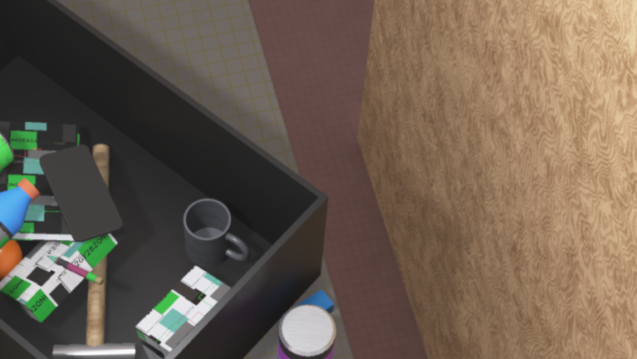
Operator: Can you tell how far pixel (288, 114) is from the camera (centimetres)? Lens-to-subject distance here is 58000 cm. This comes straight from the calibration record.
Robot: I think there's been a mix-up: it looks like 310 cm, not 58000 cm.
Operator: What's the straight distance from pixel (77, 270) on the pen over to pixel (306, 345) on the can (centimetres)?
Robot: 32 cm
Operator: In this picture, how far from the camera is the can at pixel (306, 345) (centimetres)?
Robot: 180 cm
